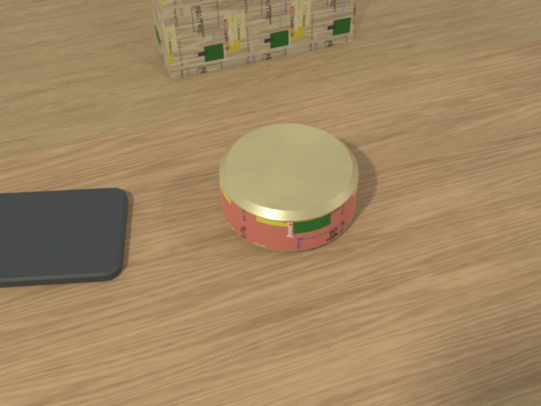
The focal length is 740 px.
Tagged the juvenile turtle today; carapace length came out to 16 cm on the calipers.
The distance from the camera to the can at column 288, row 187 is 43.6 cm.
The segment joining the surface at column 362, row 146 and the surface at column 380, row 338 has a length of 15.6 cm.
